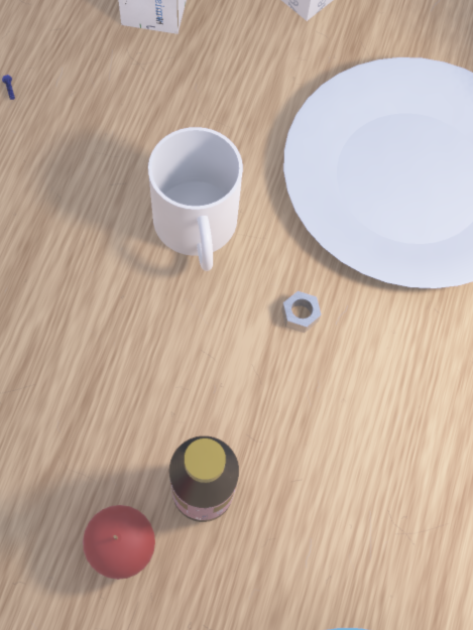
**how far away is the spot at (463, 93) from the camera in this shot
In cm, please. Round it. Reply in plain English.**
Depth: 87 centimetres.

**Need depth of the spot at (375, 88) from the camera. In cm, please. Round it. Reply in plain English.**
87 centimetres or so.

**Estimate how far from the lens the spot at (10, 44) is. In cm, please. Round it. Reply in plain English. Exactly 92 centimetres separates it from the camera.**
The camera is 92 centimetres from the spot at (10, 44).

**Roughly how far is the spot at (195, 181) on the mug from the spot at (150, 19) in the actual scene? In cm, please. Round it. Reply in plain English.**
21 centimetres

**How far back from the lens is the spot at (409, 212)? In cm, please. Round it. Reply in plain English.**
The depth is 86 centimetres.

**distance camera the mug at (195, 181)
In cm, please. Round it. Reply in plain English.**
86 centimetres from the camera.

